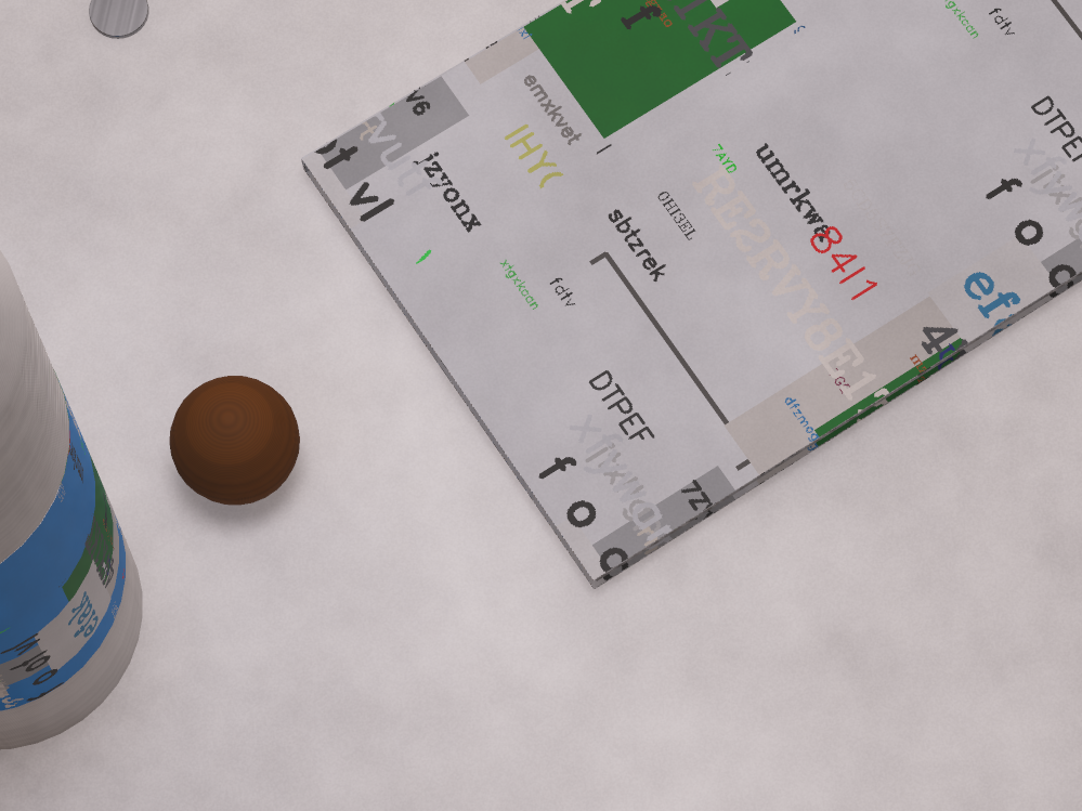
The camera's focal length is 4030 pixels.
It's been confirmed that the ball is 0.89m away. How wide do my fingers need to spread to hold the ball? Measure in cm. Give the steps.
Depth = 89.0 cm, as given
Endpoints: (176, 411), (292, 468)
Apparent size = sqrt((292 - 176)^2 + (468 - 411)^2) = 129 px
Actual size = depth * apparent size / focal length = 89.0 * 129 / 4030 = 2.8 cm
